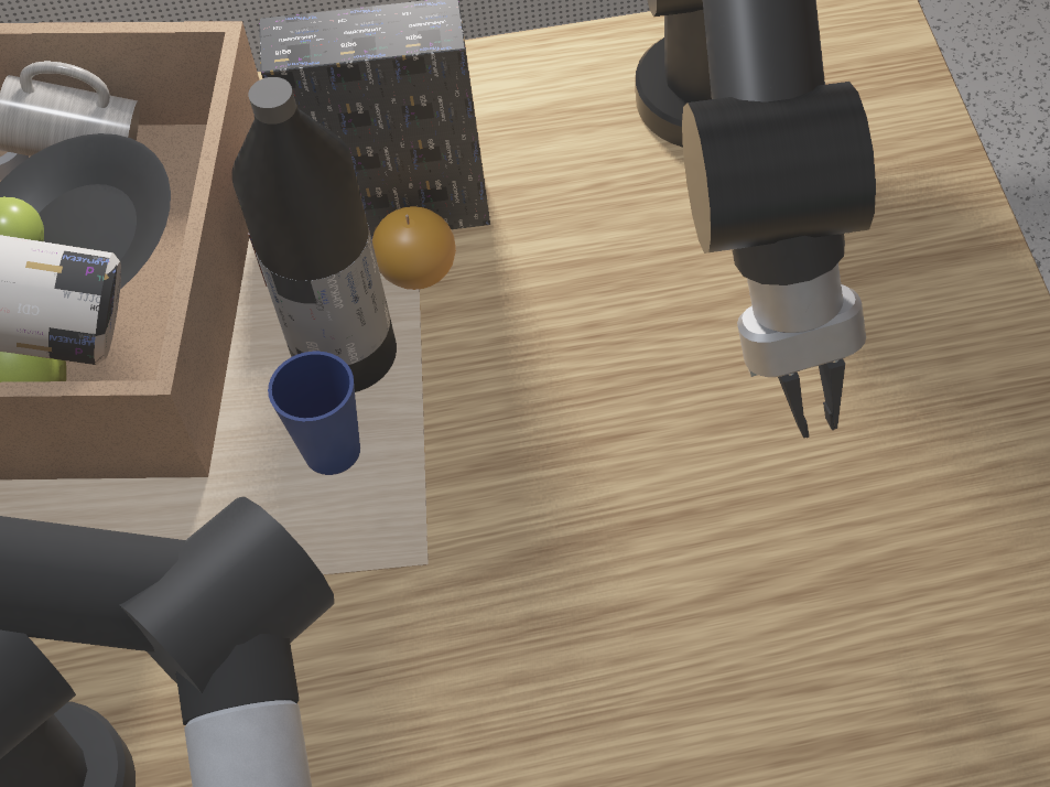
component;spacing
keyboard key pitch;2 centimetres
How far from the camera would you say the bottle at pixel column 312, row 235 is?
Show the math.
Physical size ≈ 8.5 cm
Edge pixels: (255, 249), (366, 221)
Size in the image = √((366 − 255)² + (249 − 221)²) = 114 px
Focal length ≈ 1610 px
Distance = focal length × physical size ÷ size in the image = 1610 × 8.5 ÷ 114 = 120.0 cm
